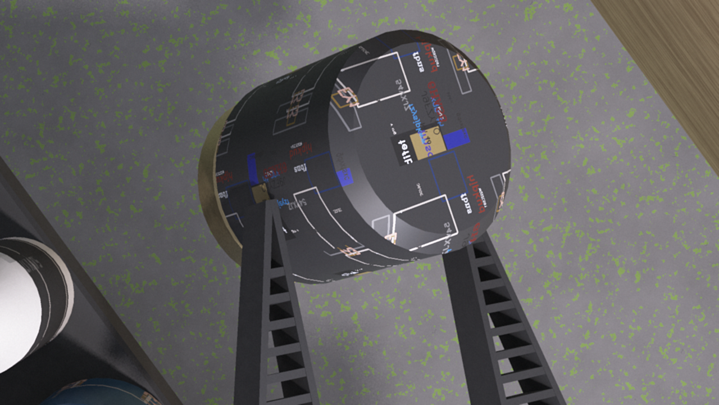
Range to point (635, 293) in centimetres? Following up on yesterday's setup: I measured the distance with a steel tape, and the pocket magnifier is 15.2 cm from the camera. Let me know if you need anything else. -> 144.2 cm, roughly.
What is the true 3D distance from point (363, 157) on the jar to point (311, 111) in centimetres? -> Just about 2.6 cm.
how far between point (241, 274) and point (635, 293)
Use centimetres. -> Around 83 cm, point to point.
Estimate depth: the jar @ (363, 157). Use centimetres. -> I'd estimate 62.1 cm.
